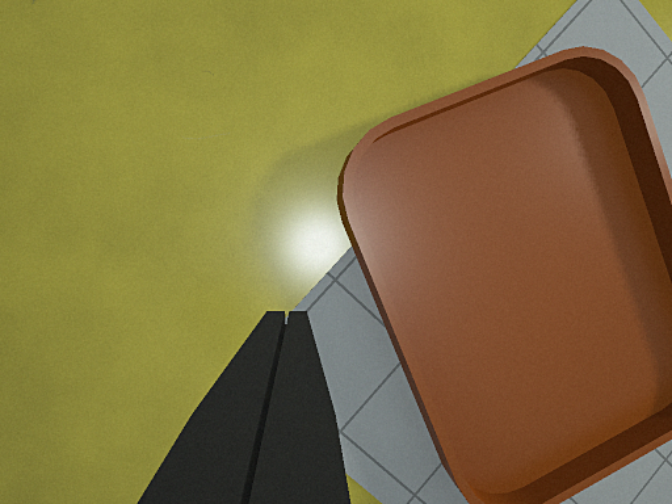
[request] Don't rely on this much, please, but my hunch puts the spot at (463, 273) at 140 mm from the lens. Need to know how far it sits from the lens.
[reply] about 174 mm
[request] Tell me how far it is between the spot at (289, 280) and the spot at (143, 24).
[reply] about 118 mm
